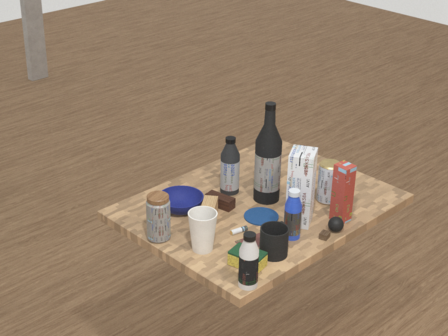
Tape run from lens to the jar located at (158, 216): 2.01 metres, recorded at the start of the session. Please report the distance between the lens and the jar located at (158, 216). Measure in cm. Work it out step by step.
Distance from the camera ≈ 201.0 cm, as given
So the depth is 201.0 cm.
